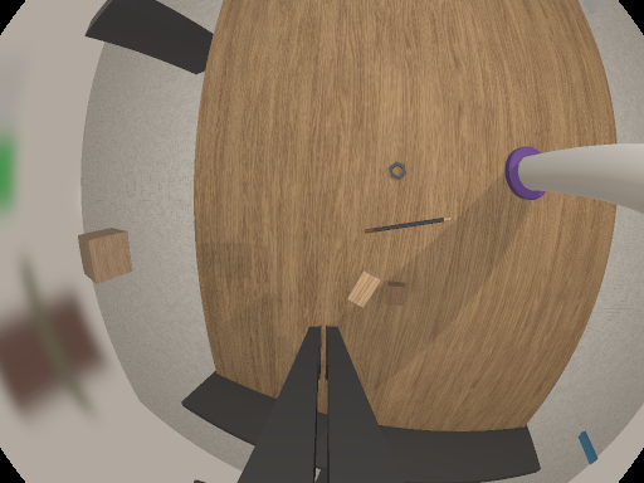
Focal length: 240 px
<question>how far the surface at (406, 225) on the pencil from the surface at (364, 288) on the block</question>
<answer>about 129 millimeters</answer>
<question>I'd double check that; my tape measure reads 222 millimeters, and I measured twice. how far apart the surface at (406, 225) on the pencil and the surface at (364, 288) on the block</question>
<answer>222 millimeters</answer>
